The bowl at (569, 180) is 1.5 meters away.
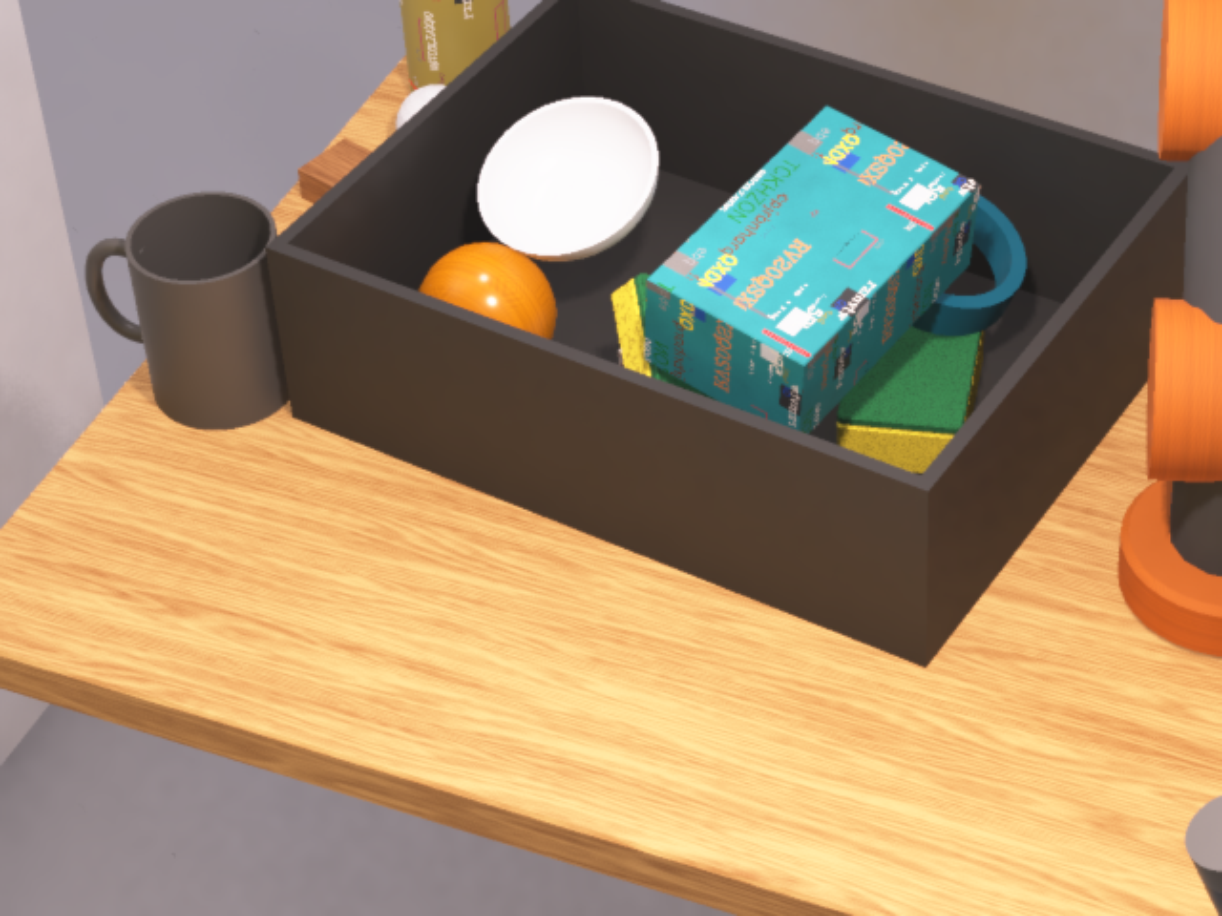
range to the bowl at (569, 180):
1.5 meters
